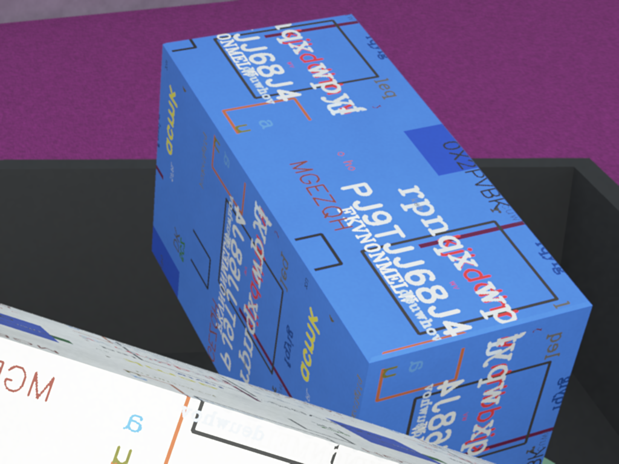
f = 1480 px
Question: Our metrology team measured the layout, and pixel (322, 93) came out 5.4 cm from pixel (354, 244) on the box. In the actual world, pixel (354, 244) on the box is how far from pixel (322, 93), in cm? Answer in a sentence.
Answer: From pixel (354, 244) on the box to pixel (322, 93) it is 5.4 cm.

